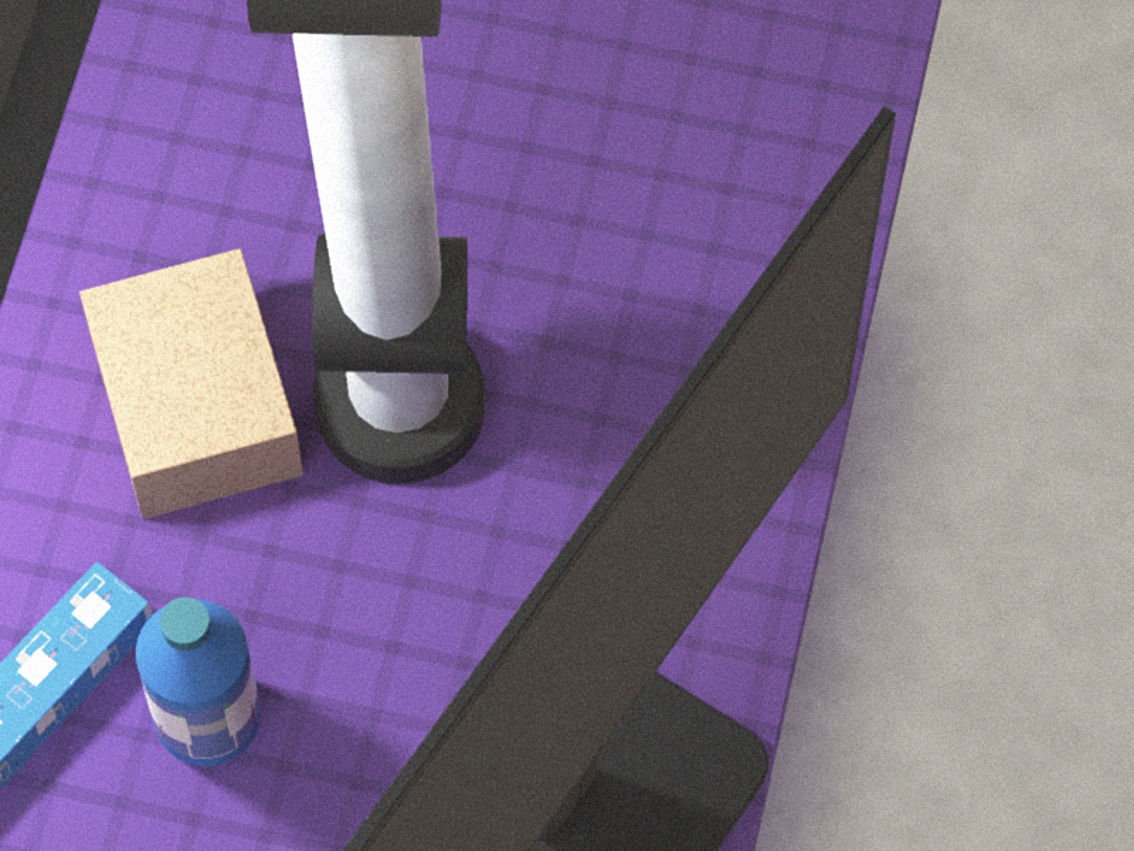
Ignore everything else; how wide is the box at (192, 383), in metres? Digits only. 0.11
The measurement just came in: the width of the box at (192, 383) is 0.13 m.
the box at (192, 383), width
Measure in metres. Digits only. 0.13
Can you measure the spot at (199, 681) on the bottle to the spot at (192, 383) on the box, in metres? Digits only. 0.28
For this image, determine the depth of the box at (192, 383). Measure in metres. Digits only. 2.87
